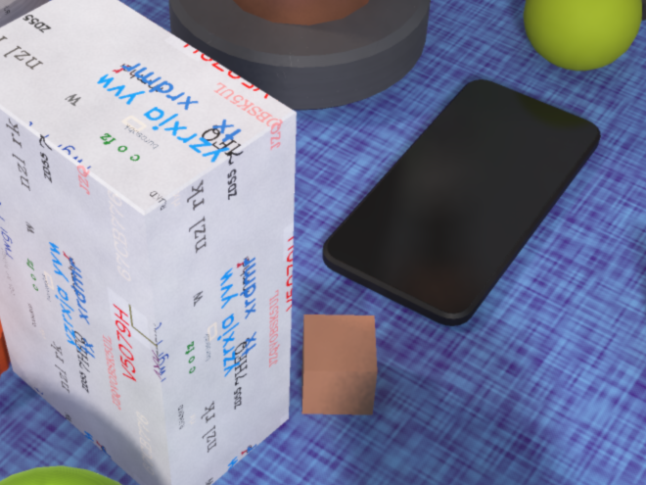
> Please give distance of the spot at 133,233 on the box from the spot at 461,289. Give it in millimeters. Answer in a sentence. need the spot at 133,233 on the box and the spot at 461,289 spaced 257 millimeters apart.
Going straight from the spot at 133,233 on the box to the spot at 461,289 covers 217 millimeters.
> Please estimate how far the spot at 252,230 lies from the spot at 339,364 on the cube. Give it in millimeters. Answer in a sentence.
Between the spot at 339,364 on the cube and the spot at 252,230, the distance is 104 millimeters.
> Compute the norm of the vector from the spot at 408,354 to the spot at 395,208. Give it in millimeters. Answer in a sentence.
The spot at 408,354 and the spot at 395,208 are 81 millimeters apart.
